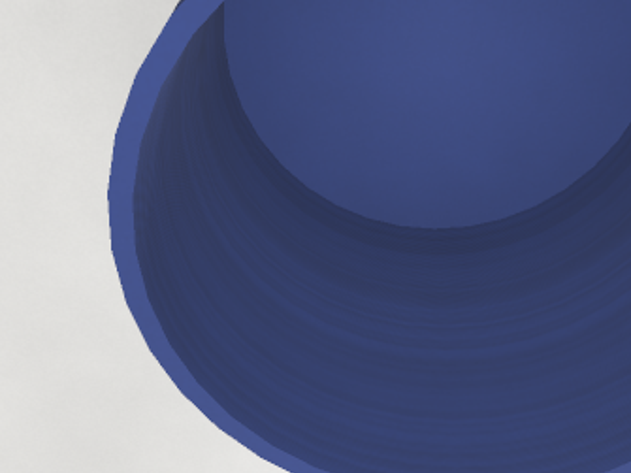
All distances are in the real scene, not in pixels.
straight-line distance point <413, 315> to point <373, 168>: 4 cm.
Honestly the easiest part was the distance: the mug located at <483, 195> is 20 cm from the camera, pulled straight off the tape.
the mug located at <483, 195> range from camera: 20 cm.
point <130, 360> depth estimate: 23 cm.
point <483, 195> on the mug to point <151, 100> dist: 11 cm.
